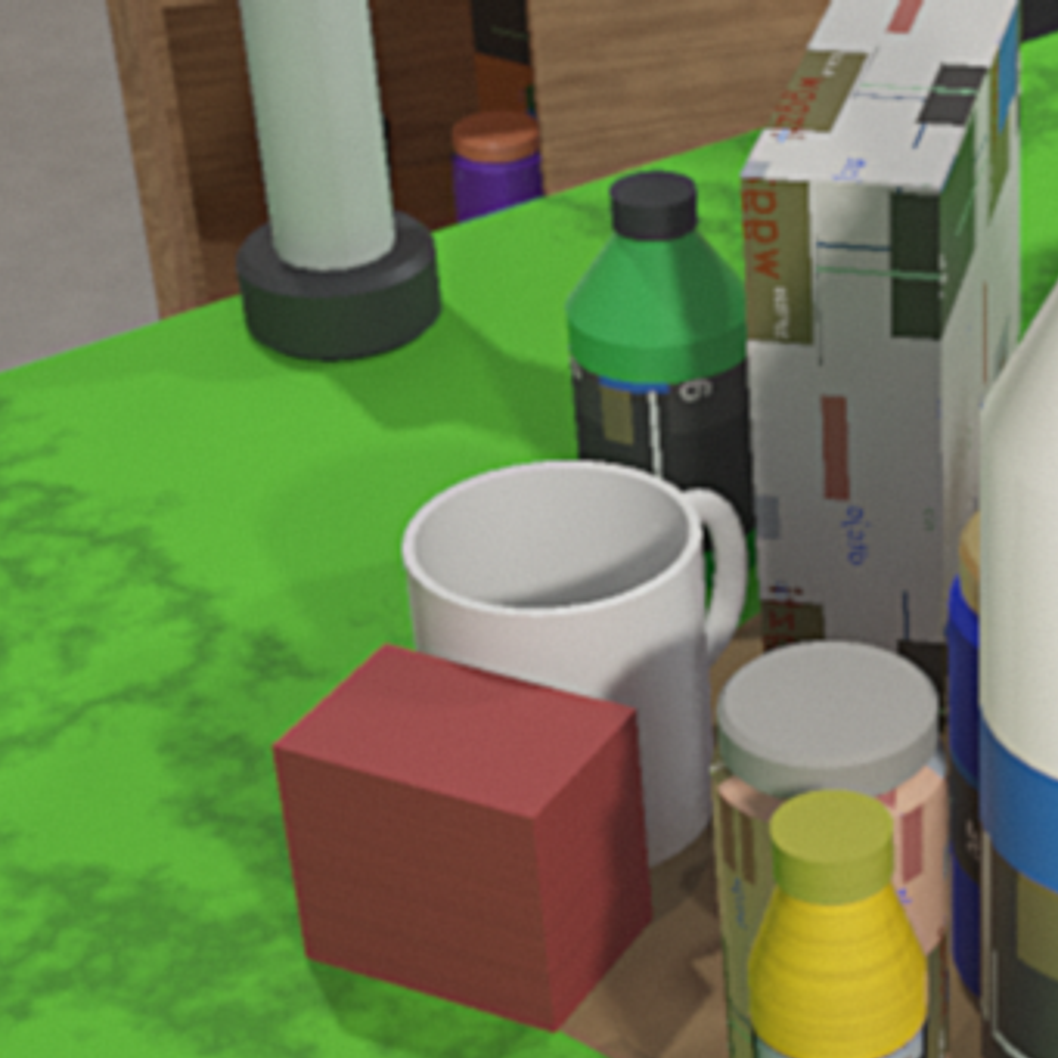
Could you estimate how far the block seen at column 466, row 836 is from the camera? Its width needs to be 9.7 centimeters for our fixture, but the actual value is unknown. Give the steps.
Physical span ~ 11.4 cm
Edge pixels: (276, 787), (648, 885)
Apparent span = sqrt((648 - 276)**2 + (885 - 787)**2) = 385 px
Focal length ~ 3100 px
Distance = focal length * physical span / apparent span = 3100 * 11.4 / 385 = 91.8 cm
